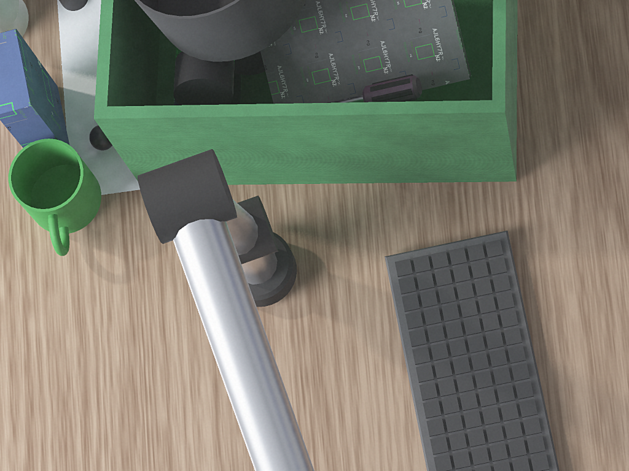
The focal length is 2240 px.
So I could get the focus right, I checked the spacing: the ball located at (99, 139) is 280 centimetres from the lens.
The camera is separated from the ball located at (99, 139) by 280 centimetres.
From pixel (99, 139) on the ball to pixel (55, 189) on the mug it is 9 centimetres.
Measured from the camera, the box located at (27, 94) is 264 centimetres away.
